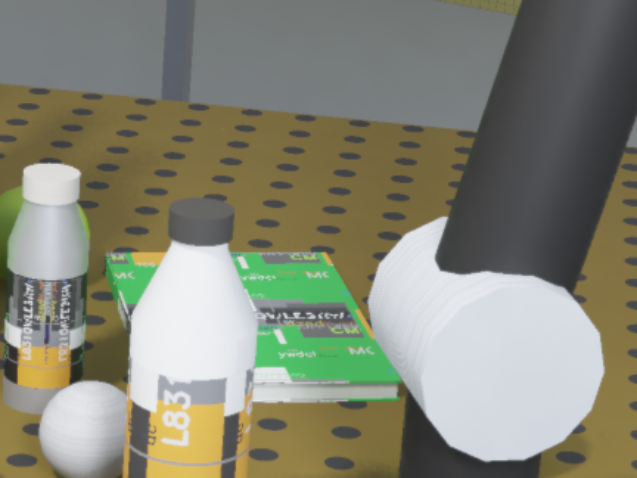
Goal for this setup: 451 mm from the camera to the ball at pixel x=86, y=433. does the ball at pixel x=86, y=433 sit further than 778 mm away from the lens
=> Yep
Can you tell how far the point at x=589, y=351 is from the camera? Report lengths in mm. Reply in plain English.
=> The camera is 1156 mm from the point at x=589, y=351.
